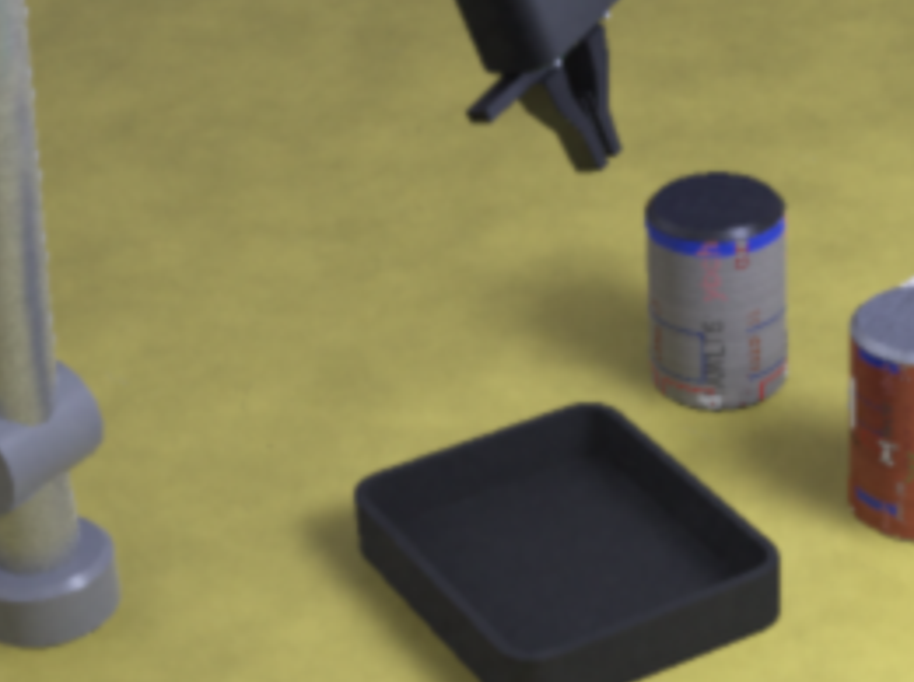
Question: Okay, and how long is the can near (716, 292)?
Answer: Probably 0.13 m.

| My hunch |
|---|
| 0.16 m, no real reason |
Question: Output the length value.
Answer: About 0.13 m, I think.

